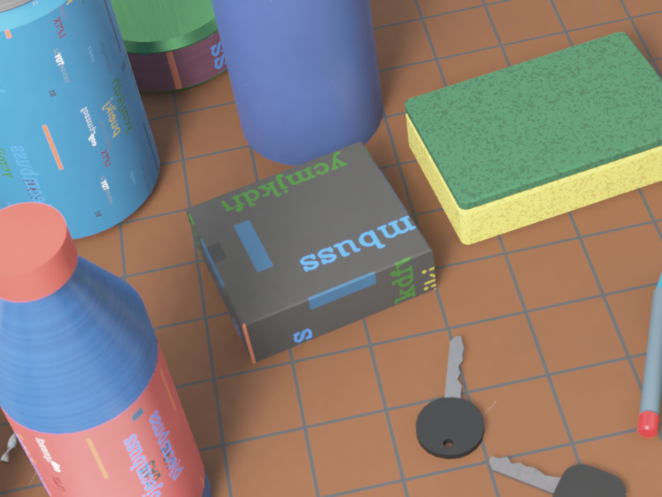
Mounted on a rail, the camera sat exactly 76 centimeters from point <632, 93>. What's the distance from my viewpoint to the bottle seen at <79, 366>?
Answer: 52.9 centimeters.
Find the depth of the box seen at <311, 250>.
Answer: The camera is 71.6 centimeters from the box seen at <311, 250>.
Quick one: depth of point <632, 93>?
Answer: The depth is 76 centimeters.
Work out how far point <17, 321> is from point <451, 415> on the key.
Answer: 24.5 centimeters
